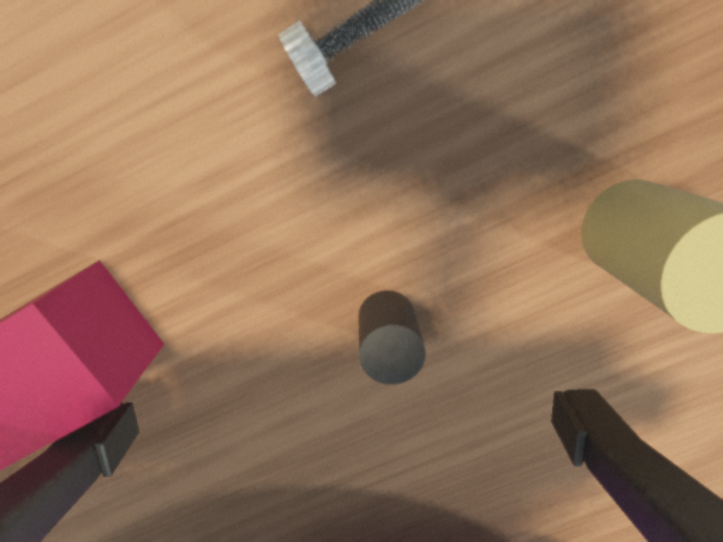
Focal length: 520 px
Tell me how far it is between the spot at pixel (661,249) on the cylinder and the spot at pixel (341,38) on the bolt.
around 7.6 cm
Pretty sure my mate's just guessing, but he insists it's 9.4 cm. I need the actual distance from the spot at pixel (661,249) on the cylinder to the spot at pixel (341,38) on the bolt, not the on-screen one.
around 7.6 cm
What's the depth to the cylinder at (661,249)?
around 9.9 cm
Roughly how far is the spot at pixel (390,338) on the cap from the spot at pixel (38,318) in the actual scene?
around 7.3 cm
